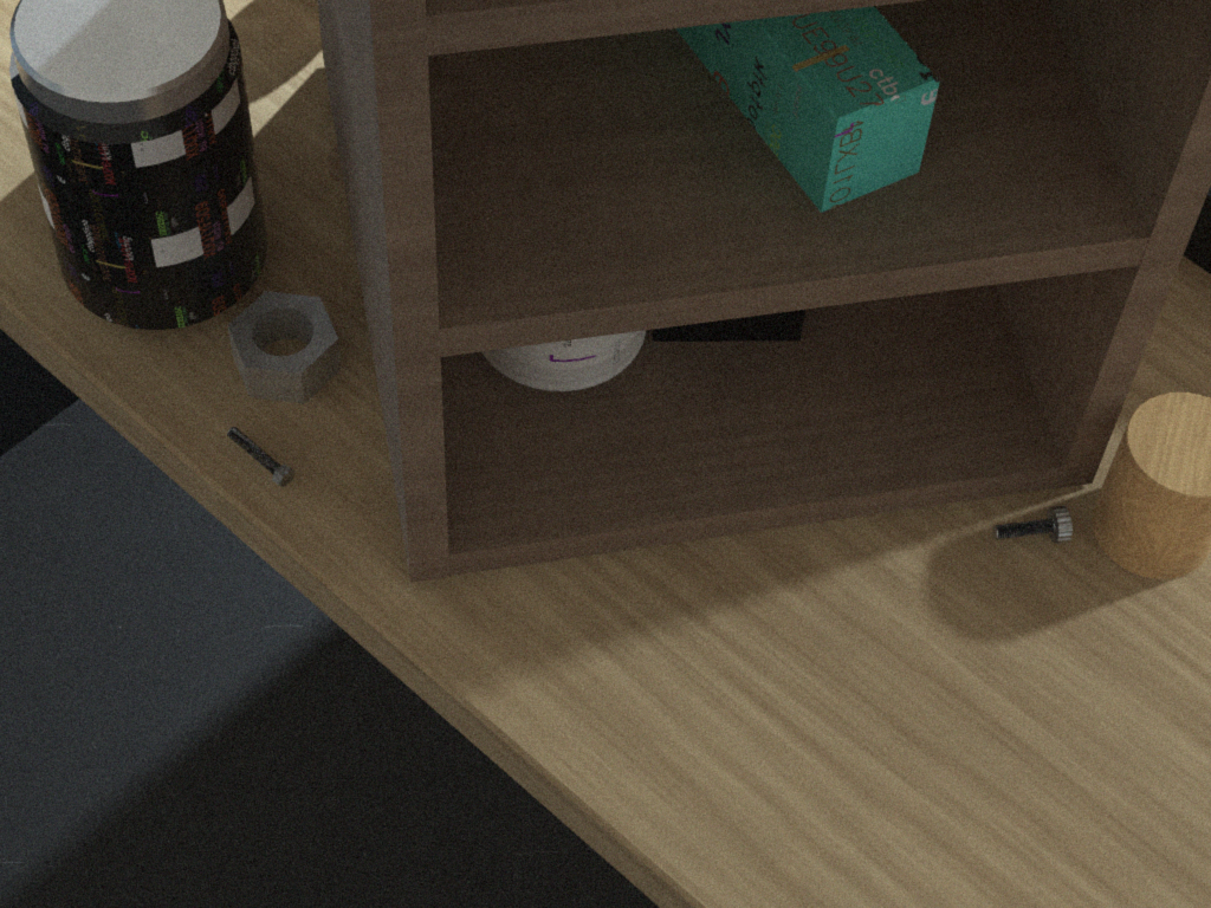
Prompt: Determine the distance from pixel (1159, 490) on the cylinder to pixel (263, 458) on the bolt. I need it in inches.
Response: ~13.3 inches

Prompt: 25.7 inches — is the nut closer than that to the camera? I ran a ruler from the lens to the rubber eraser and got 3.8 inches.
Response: No

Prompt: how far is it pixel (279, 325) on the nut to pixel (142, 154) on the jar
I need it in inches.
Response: Roughly 4.2 inches.

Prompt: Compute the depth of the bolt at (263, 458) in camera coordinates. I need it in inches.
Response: 33.2 inches or so.

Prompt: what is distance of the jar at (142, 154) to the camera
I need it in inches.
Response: 31.2 inches.

